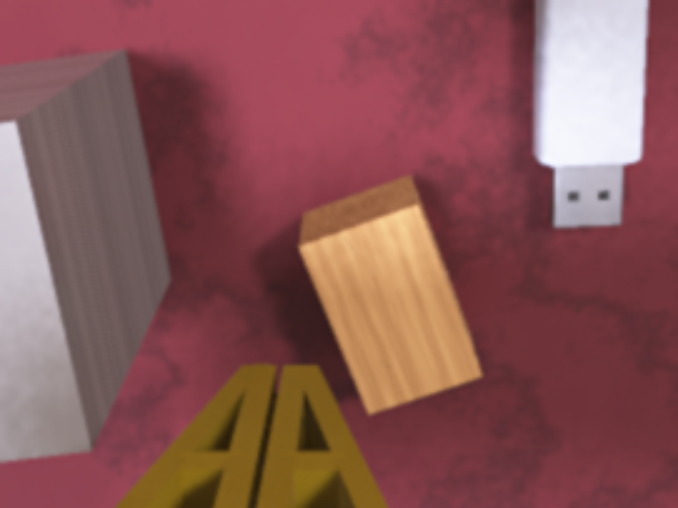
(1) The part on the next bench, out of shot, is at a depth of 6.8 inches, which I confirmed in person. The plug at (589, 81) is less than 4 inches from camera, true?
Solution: no
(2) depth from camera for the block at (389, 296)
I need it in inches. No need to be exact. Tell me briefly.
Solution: I'd say 6 inches.
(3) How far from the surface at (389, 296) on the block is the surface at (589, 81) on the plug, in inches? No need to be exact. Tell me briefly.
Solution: Close to 2 inches.
